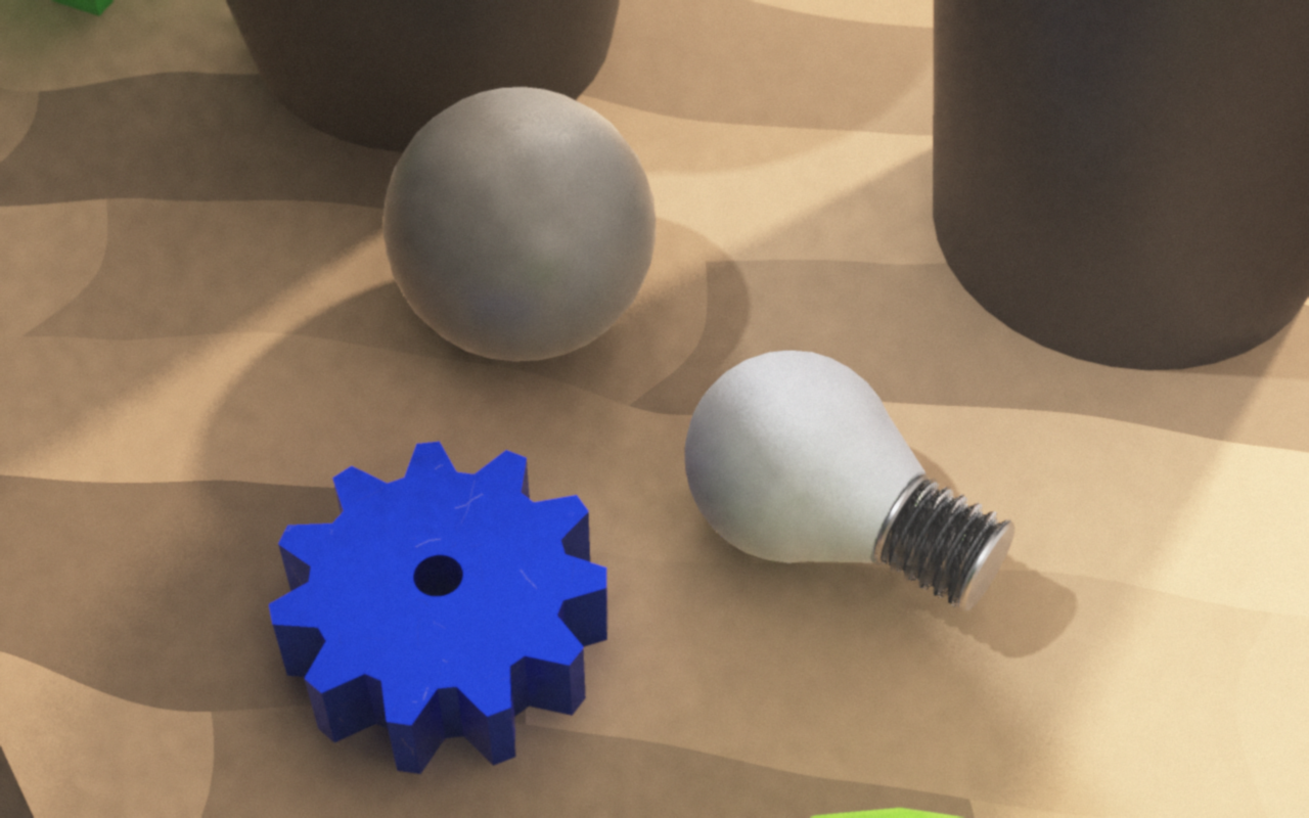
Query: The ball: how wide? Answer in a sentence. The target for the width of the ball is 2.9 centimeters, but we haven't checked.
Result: The true width of the ball is 3.8 centimeters.
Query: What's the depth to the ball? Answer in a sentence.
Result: The distance from the camera to the ball is 26 centimeters.
